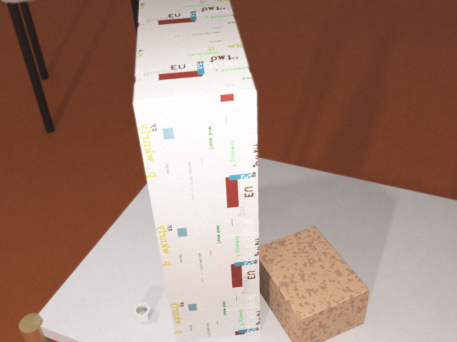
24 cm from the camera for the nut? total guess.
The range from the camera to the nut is 42.2 cm.
